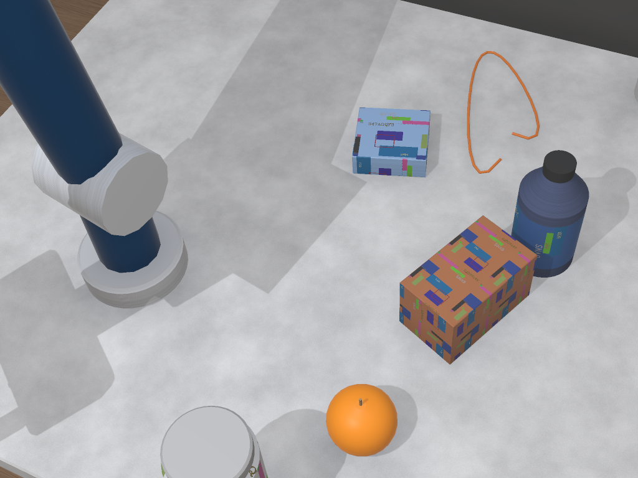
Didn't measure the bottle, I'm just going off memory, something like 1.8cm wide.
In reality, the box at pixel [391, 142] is 8.3cm wide.
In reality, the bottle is 6.4cm wide.
